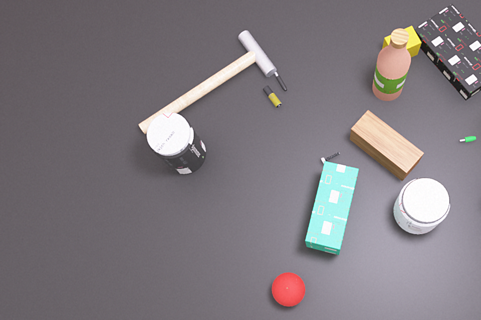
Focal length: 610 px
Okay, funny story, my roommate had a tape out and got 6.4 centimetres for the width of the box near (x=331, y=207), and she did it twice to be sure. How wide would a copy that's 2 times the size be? 12.8 centimetres
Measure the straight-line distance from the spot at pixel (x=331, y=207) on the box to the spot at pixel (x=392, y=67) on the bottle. 27.6 centimetres
